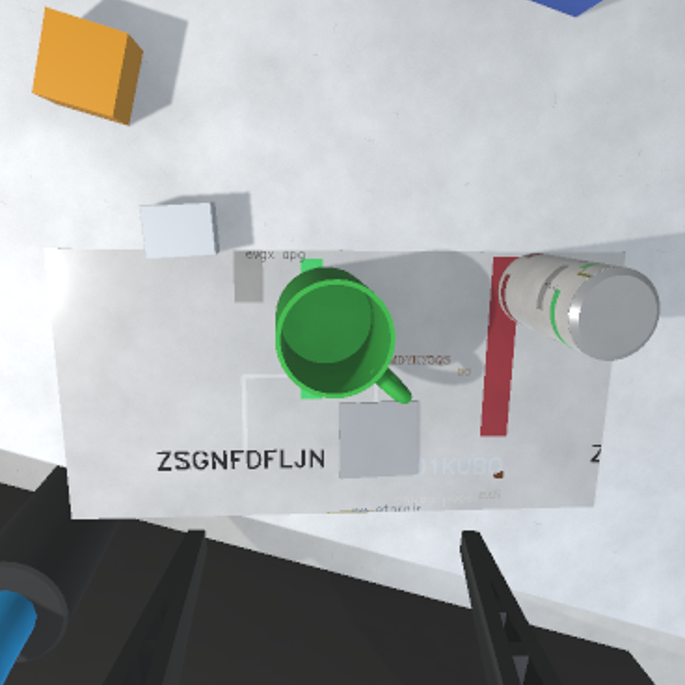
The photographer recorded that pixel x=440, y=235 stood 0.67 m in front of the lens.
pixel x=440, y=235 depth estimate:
0.67 m
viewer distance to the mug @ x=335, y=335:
0.673 m
